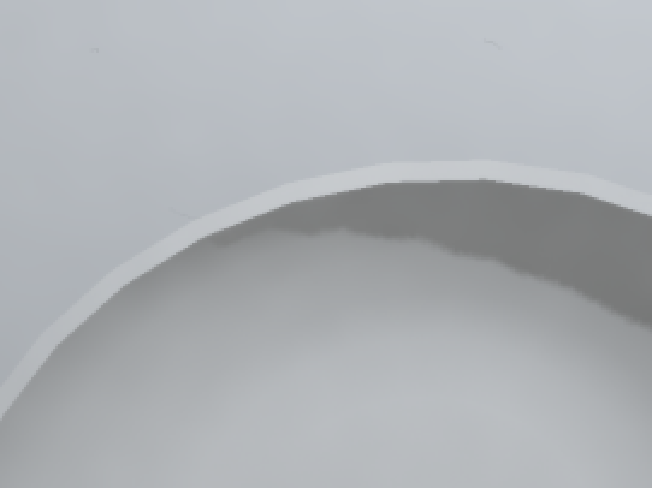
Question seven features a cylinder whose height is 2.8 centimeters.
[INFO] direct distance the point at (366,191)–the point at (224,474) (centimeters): 7.5
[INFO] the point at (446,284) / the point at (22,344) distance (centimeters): 8.3
